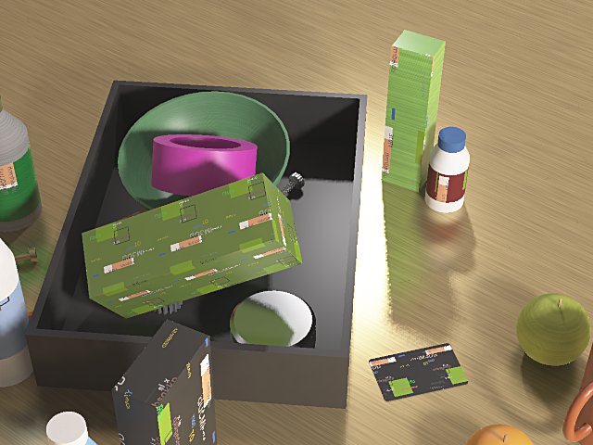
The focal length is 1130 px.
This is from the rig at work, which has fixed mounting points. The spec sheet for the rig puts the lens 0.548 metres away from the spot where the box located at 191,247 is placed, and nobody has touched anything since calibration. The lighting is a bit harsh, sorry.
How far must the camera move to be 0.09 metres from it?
Going by the figure you gave, it's 0.458 metres.
